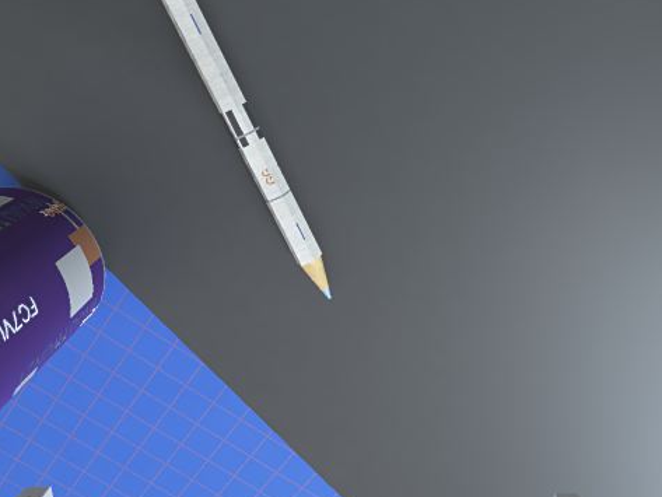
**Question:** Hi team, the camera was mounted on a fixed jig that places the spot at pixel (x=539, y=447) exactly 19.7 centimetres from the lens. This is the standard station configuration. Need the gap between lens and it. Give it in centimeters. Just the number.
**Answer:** 19.7

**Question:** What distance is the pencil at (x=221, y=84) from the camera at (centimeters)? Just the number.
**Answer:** 15.8

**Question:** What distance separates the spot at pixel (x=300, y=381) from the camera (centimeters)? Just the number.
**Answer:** 19.7

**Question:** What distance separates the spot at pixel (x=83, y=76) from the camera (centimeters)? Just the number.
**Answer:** 16.8

